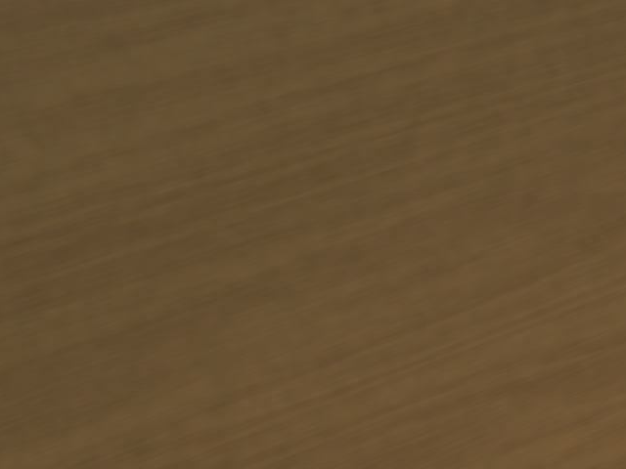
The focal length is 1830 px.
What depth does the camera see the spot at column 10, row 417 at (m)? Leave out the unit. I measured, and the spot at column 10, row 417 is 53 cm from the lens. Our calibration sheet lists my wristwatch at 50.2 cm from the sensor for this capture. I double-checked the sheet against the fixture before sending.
0.53
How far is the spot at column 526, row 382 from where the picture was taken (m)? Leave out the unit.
0.661
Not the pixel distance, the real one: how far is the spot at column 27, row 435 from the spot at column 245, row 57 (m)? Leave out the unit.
0.128
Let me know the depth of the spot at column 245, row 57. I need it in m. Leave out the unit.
0.543
